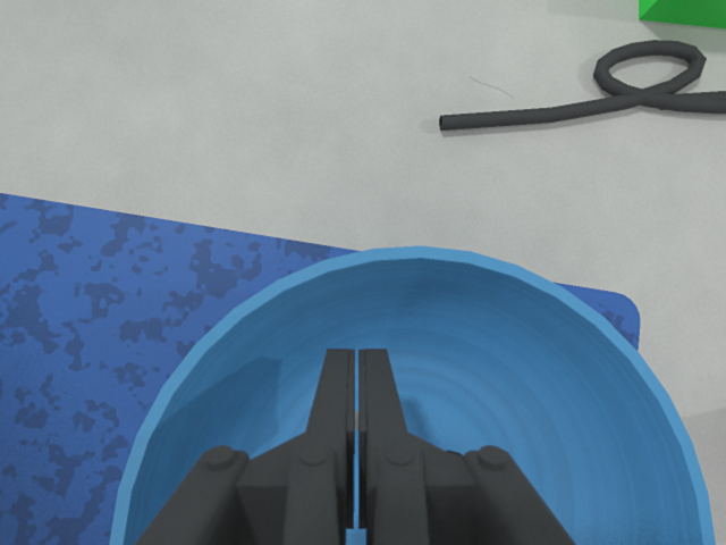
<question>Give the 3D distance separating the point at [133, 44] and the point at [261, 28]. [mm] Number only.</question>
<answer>44</answer>
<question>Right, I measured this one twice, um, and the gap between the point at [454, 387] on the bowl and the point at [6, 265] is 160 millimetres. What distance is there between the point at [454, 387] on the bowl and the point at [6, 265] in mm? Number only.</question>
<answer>160</answer>
